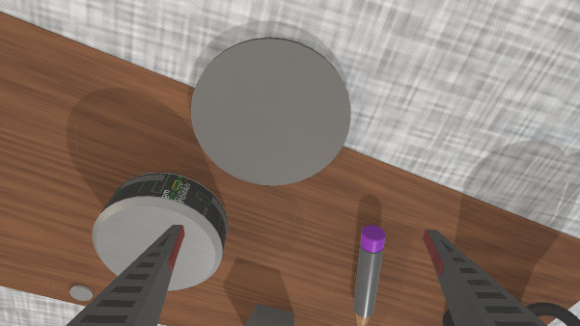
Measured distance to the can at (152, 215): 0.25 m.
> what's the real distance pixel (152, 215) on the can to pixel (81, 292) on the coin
0.171 m
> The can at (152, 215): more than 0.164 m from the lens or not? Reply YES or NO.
YES
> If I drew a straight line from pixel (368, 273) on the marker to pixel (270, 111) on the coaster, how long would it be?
0.17 m
